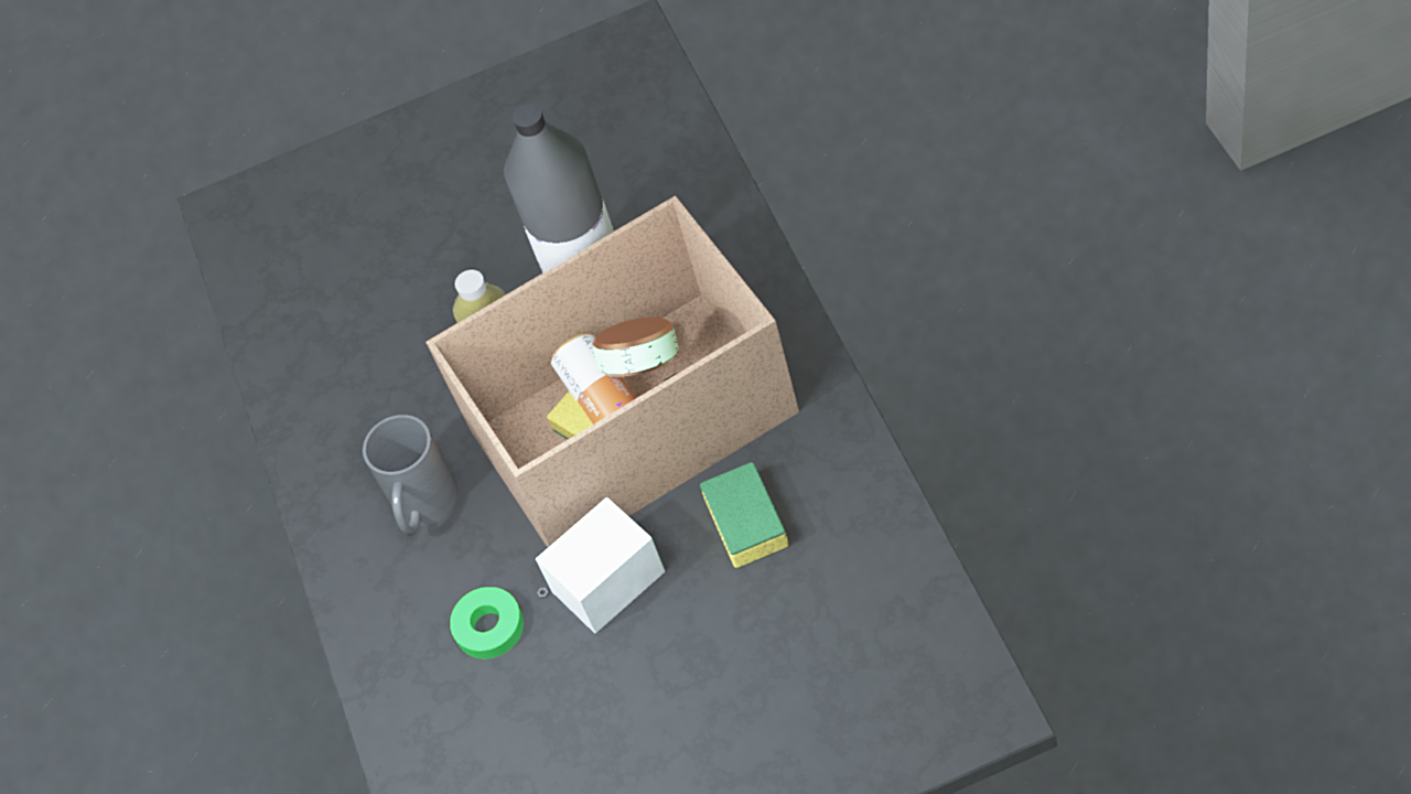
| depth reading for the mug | 2.23 m |
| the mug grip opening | 0.07 m |
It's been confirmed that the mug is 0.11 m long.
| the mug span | 0.11 m |
